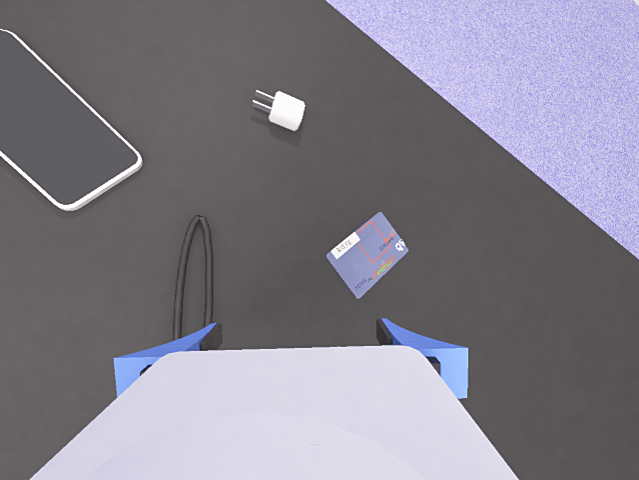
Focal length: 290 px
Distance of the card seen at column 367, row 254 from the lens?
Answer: Approximately 11.8 in
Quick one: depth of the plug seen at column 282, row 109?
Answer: Approximately 11 in
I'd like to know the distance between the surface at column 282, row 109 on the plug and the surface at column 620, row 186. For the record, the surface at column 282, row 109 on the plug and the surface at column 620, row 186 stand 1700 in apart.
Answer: About 103.7 in, going by the photo. Is 1700 in a typo?
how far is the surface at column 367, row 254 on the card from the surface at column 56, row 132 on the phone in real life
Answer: Approximately 10.9 in
